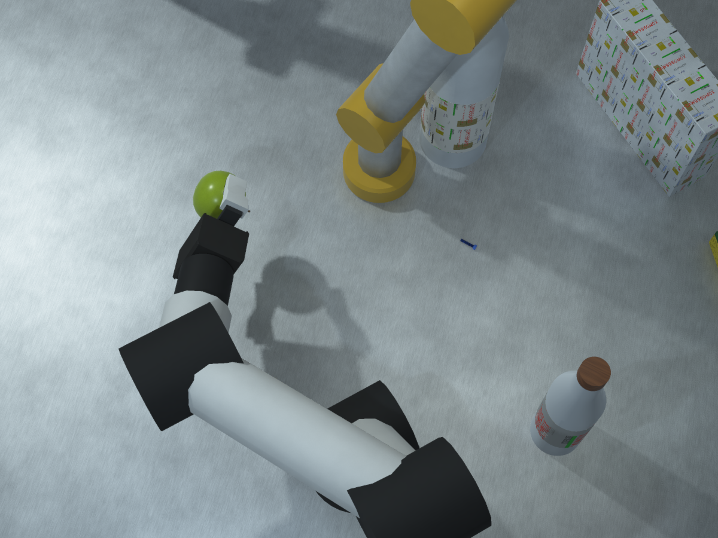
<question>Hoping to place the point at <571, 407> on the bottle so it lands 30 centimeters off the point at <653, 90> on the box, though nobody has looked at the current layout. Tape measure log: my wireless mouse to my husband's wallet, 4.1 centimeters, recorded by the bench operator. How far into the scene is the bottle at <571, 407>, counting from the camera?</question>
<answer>108.6 centimeters.</answer>
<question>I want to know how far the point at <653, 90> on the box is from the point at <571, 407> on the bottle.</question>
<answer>42.1 centimeters.</answer>
